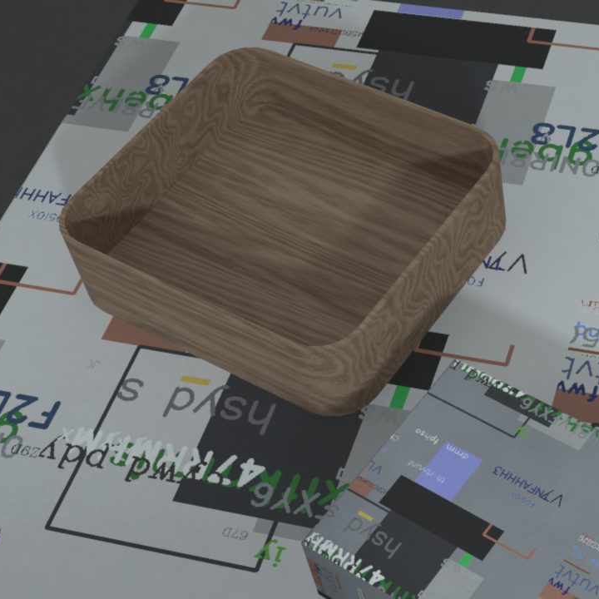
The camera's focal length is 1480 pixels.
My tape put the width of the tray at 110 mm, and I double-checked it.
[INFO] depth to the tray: 456 mm
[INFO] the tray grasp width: 110 mm
